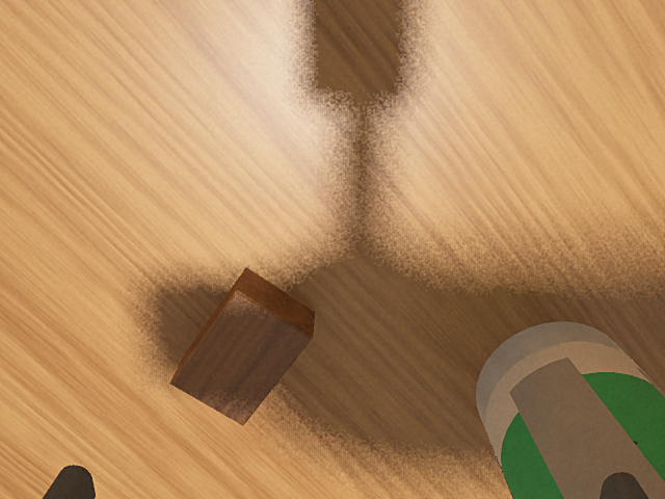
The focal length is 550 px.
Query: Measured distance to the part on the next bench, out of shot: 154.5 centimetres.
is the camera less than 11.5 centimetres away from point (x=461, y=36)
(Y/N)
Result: N
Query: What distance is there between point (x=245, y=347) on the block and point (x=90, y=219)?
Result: I get 6.9 centimetres.
